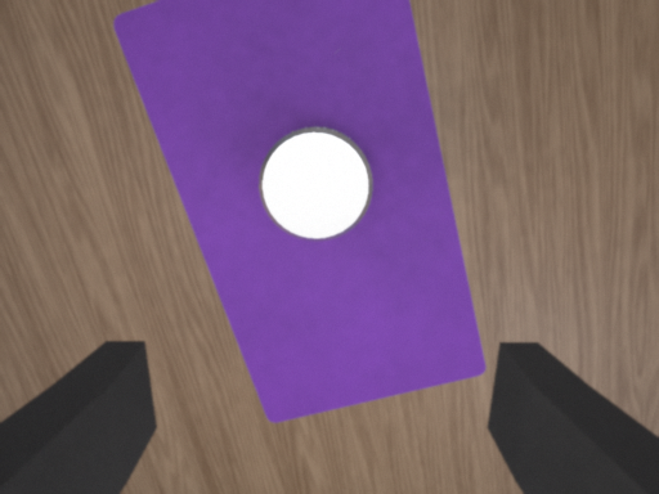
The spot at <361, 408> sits 40.2cm from the camera.
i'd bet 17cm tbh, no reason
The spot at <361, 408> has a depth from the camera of 40.2cm.
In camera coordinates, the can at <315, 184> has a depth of 30.6cm.
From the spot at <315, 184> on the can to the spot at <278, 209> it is 3.4cm.
